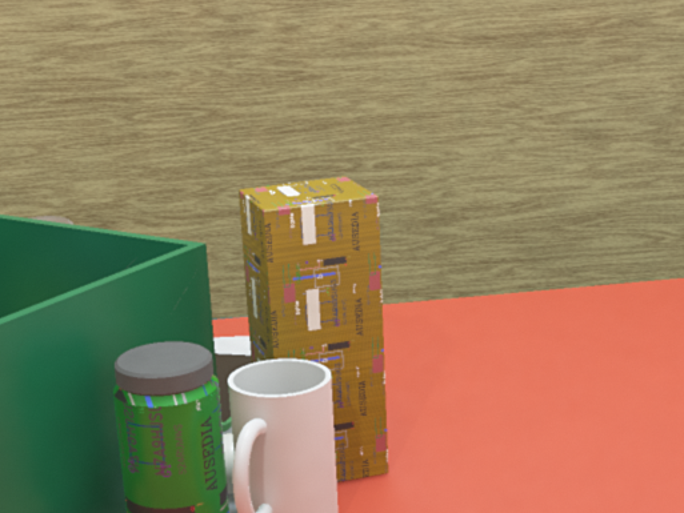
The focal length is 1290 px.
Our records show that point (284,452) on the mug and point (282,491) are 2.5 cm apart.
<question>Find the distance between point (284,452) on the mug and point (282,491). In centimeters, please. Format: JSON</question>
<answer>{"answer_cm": 2.5}</answer>
